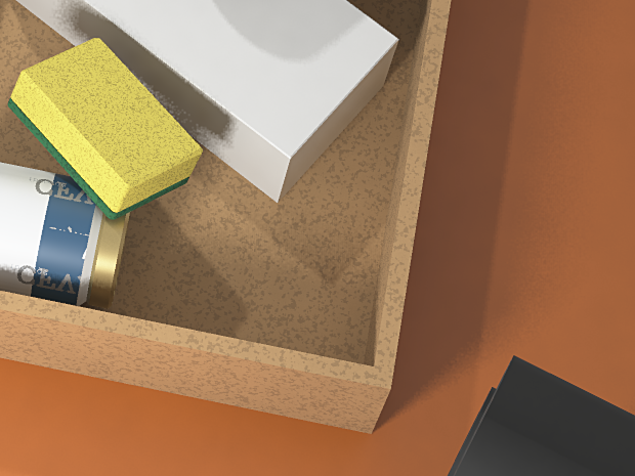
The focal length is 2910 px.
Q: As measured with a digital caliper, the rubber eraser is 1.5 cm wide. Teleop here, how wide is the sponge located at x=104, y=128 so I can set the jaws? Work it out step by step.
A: Depth ≈ 167.8 cm
Edge pixels: (61, 165), (146, 88)
Size in the image = √((146 - 61)² + (165 - 88)²) = 115 px
Physical size = depth · size in the image / focal length = 167.8 · 115 / 2910 = 6.6 cm
